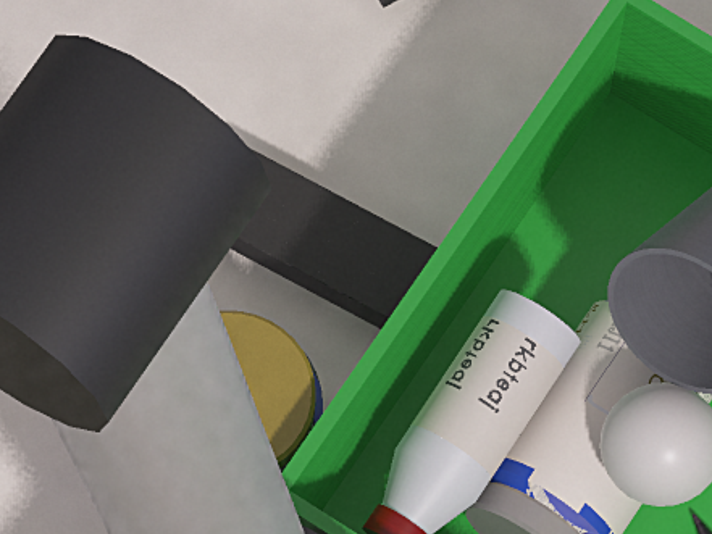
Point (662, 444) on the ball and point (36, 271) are 0.57 meters apart.
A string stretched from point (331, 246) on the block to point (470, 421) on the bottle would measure 0.15 meters.
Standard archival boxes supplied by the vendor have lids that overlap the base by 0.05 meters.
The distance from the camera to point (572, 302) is 2.21 meters.
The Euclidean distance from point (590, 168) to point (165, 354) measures 0.63 meters.
